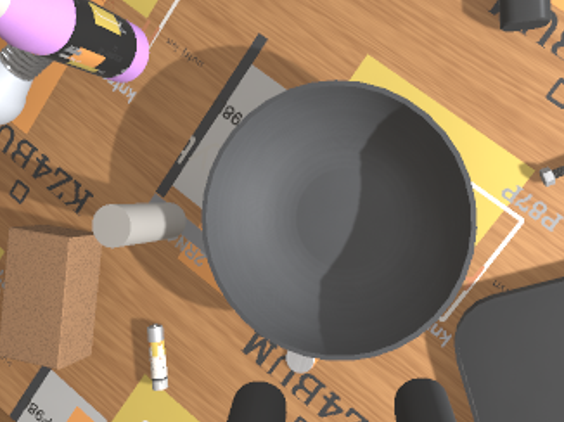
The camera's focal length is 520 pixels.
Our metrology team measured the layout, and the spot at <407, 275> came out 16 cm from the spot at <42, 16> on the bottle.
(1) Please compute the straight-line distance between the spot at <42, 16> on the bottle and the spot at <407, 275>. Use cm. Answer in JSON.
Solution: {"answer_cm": 16}
